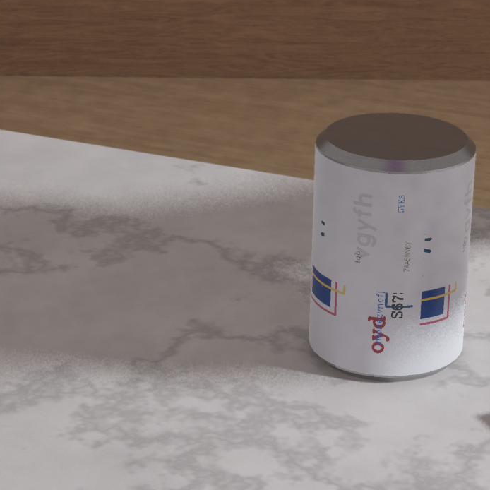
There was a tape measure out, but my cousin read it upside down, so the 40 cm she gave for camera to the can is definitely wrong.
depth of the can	83.5 cm.
